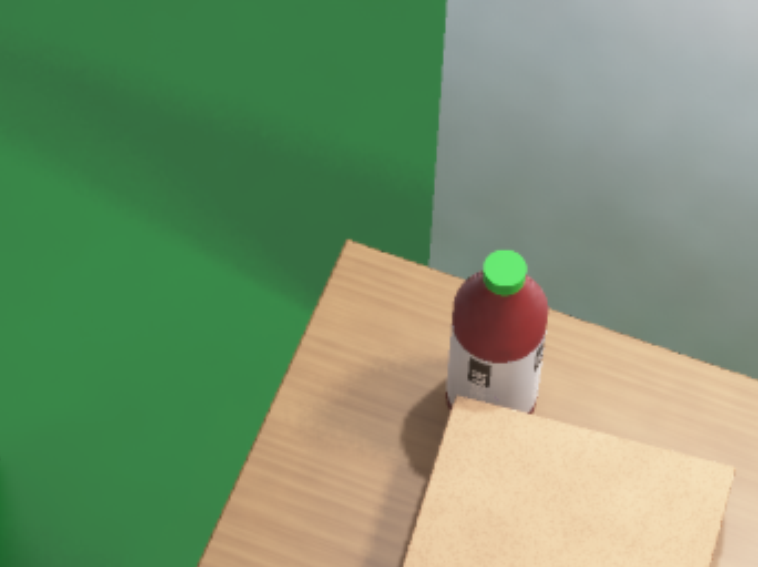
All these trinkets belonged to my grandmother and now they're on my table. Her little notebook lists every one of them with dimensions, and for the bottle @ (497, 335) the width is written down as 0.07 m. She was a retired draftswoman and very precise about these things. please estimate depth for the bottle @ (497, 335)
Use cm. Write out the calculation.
Physical size = 7.0 cm (given)
Edges: (453, 328), (544, 336)
Size in the image = sqrt((544 - 453)^2 + (336 - 328)^2) = 91 px
Focal length: about 3380 px
Distance from the camera = focal length * physical size / size in the image = 3380 * 7.0 / 91 = 260.0 cm
